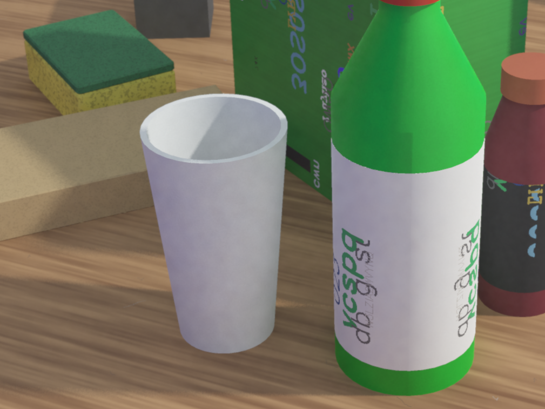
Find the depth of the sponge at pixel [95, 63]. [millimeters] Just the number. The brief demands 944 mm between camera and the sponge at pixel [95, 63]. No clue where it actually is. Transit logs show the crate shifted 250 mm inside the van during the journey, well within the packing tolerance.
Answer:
870
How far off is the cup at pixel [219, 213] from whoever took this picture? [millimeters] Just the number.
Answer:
614
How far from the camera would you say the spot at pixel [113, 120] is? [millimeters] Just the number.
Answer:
827
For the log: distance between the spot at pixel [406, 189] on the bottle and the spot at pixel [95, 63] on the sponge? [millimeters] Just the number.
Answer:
353
